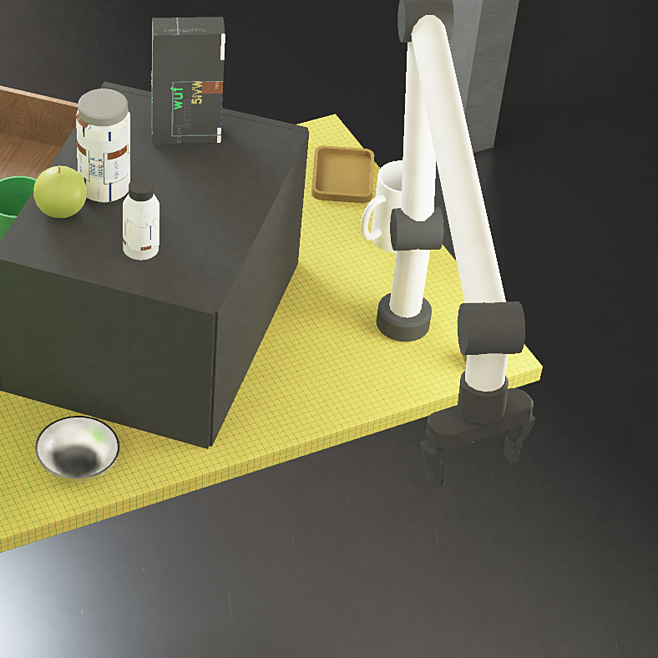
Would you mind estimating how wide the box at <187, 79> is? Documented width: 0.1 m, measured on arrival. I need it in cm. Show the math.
Real span = 10.0 cm (from the question)
Answer: 10.0 cm
